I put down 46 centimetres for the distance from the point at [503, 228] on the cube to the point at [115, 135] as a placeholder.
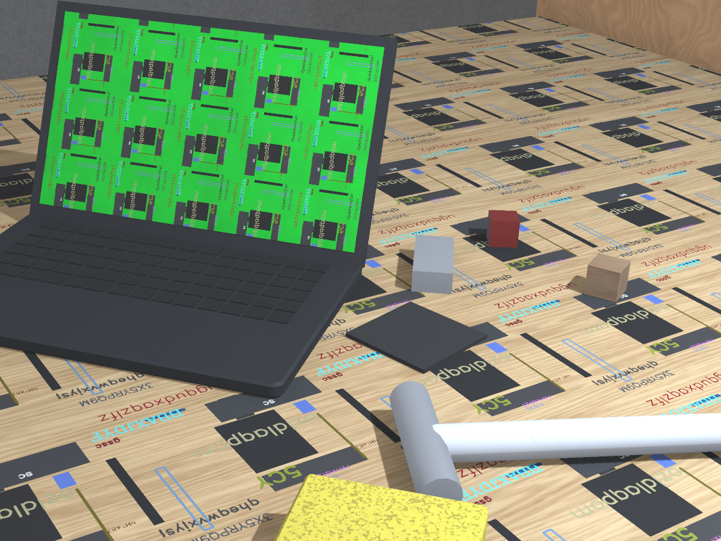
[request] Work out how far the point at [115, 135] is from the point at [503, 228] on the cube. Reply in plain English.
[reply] The segment joining the point at [503, 228] on the cube and the point at [115, 135] has a length of 35.5 centimetres.
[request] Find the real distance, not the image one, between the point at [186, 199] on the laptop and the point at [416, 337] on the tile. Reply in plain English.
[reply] The 3D distance between the point at [186, 199] on the laptop and the point at [416, 337] on the tile comes to 25.9 centimetres.
